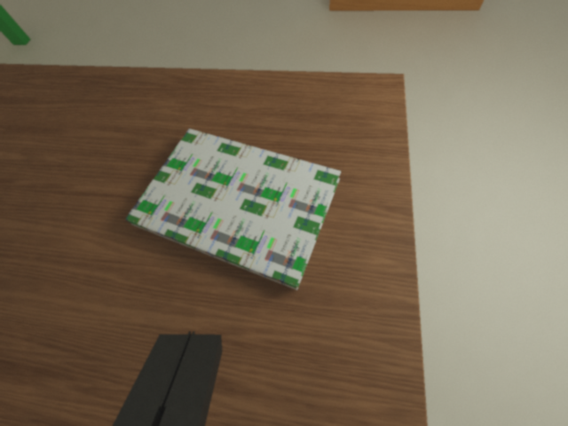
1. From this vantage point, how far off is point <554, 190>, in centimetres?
110
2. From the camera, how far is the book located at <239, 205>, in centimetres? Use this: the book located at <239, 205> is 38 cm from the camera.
38
